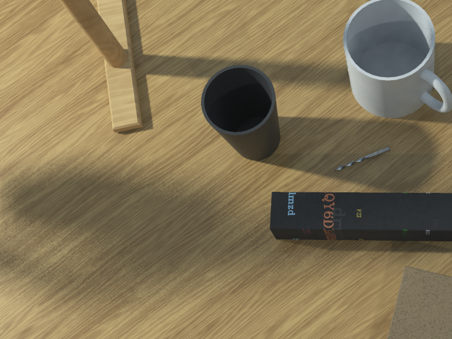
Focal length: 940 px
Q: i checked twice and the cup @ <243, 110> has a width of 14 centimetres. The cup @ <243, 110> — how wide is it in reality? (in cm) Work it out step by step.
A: Real size = 14.0 cm (from the question)
There's nothing to calculate: the width is 14.0 cm.
